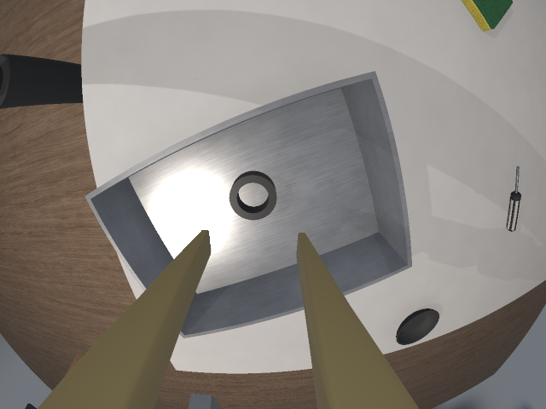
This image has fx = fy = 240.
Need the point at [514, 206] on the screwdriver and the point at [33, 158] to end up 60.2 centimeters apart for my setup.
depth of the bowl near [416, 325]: 36 centimeters.
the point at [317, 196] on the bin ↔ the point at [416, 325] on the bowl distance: 34.1 centimeters.
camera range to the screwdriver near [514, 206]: 26.8 centimeters.
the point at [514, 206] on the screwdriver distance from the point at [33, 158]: 190.8 centimeters.
